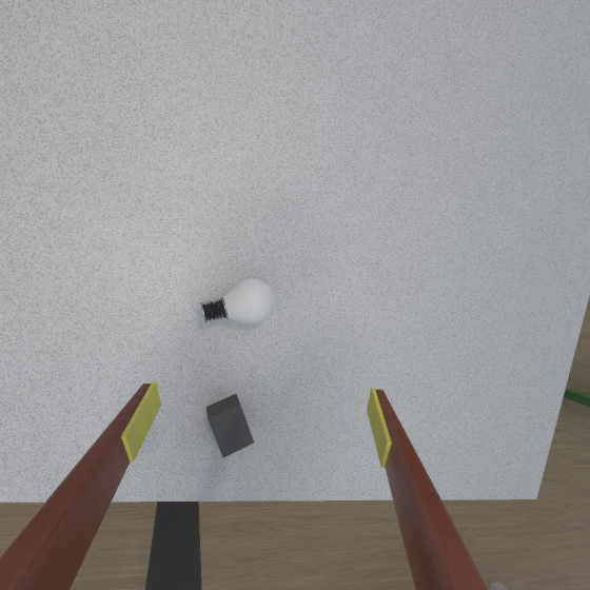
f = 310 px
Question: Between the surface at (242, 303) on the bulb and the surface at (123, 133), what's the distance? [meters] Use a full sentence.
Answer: The 3D distance between the surface at (242, 303) on the bulb and the surface at (123, 133) comes to 0.224 metres.

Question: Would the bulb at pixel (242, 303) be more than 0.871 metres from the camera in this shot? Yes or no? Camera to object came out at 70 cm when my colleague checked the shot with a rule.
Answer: no

